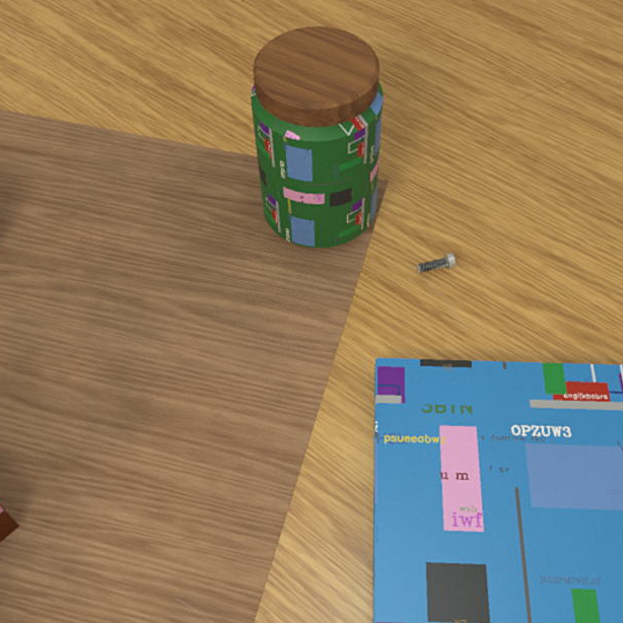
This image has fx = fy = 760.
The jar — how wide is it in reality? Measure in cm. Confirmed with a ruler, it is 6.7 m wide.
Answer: 6.7 m can't be right. It looks like about 6.7cm.
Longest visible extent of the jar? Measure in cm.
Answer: 12.1cm
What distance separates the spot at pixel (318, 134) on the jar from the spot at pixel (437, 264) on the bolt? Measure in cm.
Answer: 11.2cm
